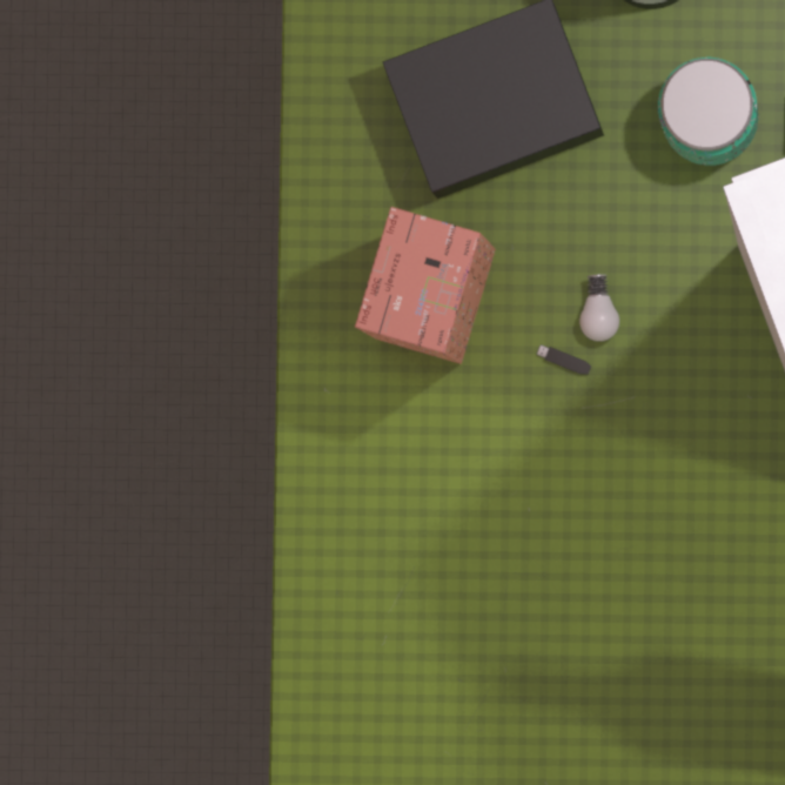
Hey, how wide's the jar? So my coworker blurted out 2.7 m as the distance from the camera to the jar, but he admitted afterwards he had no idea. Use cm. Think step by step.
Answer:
Distance from the camera: about 373.2 cm
Endpoints: (658, 111), (757, 111)
Size in the image = 757 - 658 = 99 px
Focal length: about 4860 px
True size = distance from the camera * size in the image / focal length = 373.2 * 99 / 4860 = 7.6 cm
